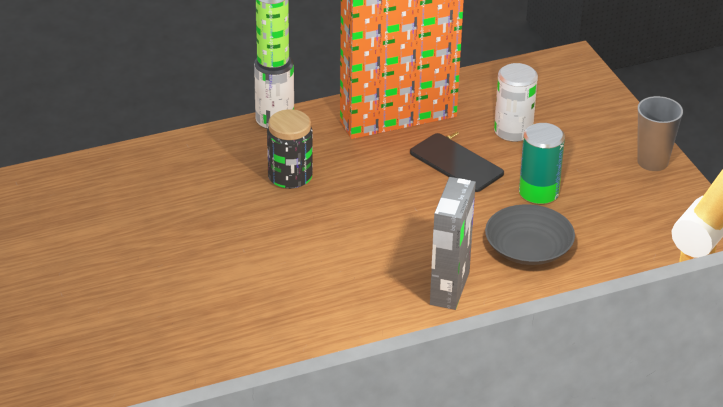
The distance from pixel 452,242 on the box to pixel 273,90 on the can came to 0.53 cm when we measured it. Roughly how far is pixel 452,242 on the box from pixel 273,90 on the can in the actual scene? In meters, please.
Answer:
Roughly 0.53 metres. The 0.53 cm figure must have the wrong number or unit.
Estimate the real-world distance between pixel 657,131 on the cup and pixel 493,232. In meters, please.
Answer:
About 0.33 metres.
